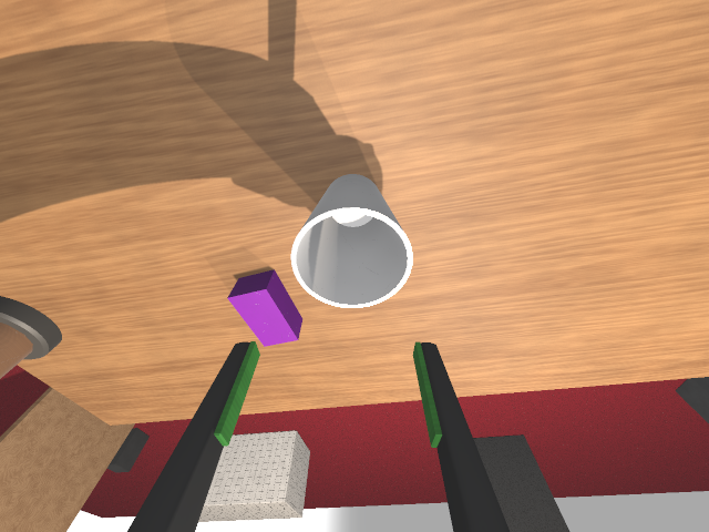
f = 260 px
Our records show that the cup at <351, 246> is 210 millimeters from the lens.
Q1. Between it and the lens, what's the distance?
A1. 210 millimeters.

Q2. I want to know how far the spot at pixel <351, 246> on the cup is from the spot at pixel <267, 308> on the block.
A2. Approx. 108 millimeters.

